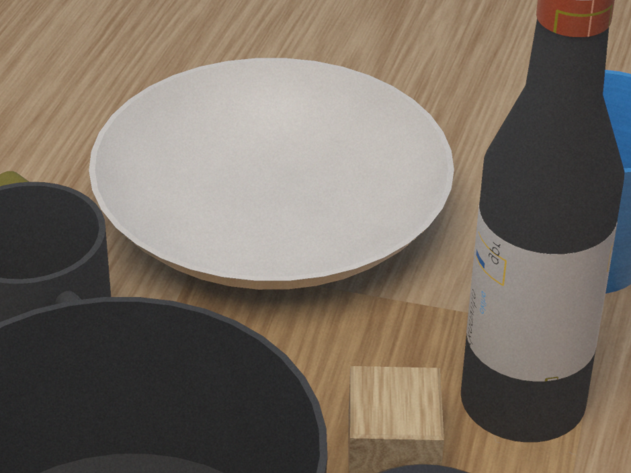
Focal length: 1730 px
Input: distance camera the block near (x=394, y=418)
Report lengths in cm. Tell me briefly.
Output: It's roughly 76.1 centimetres from the lens.
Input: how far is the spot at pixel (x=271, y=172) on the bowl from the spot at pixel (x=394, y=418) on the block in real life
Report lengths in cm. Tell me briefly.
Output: Just about 22.6 centimetres.
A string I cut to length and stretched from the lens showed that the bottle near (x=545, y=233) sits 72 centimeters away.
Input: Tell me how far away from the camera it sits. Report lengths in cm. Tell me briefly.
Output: Depth: 72 centimetres.
